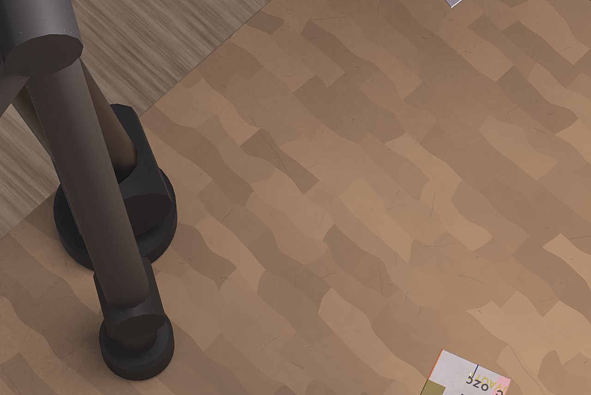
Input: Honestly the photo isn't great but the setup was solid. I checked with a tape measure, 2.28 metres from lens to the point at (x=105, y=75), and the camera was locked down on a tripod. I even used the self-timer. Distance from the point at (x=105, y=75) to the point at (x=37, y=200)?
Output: approximately 0.17 metres
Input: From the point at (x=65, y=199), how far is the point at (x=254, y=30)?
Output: approximately 0.22 metres
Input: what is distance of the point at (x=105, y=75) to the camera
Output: 2.28 metres
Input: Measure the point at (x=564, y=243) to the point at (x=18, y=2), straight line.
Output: approximately 0.65 metres
